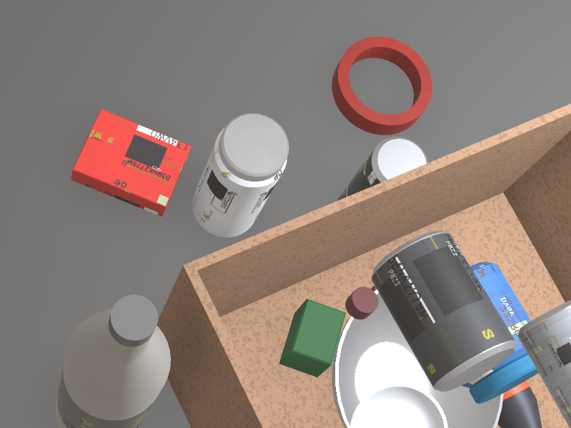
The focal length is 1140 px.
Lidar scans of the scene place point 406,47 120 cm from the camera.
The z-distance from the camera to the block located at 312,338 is 103 cm.
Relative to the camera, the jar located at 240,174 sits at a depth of 97 cm.
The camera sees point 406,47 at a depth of 120 cm.
